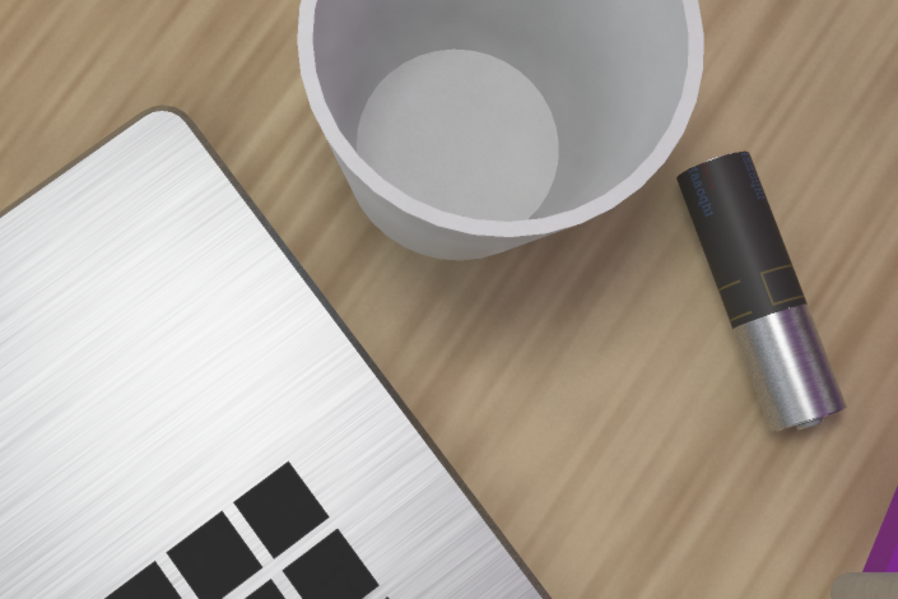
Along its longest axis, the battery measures 6.6 cm.
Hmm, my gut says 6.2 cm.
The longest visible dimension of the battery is 6.6 cm.
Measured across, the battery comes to 1.8 cm.
